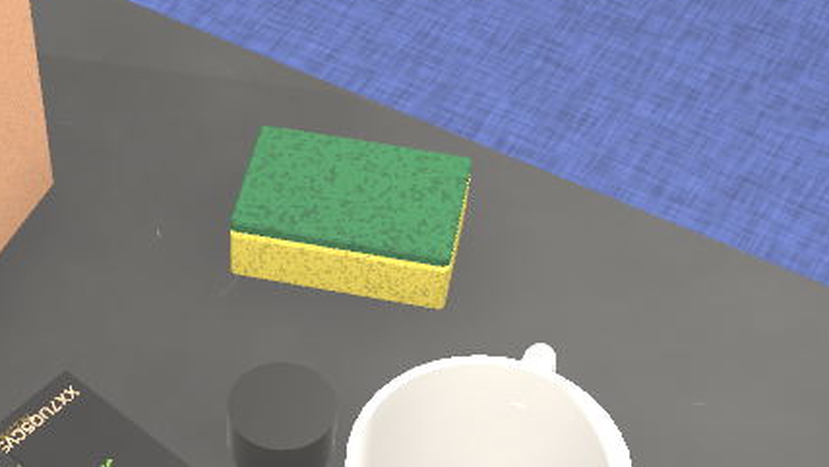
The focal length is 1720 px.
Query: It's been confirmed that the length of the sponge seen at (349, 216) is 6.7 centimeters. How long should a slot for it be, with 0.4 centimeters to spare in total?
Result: 7.1 centimeters
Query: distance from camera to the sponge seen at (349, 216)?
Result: ~51.5 centimeters
